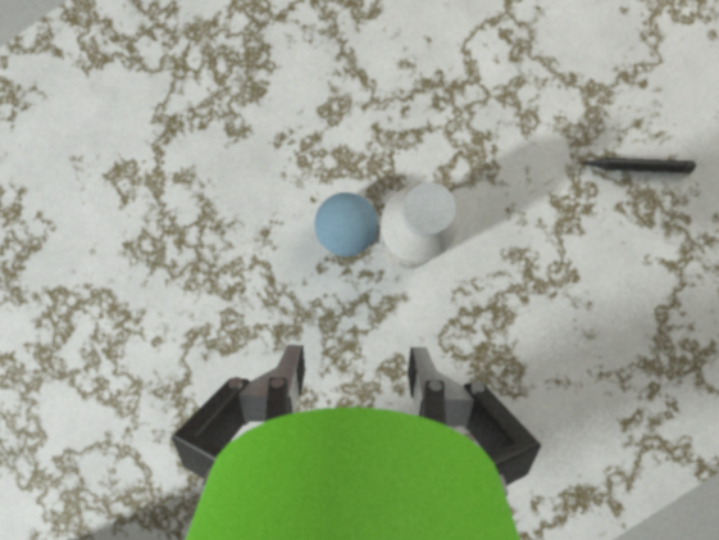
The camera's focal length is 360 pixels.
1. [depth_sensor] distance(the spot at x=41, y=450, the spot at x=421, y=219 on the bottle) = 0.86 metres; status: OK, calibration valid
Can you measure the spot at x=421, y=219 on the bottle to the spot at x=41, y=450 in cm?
86cm
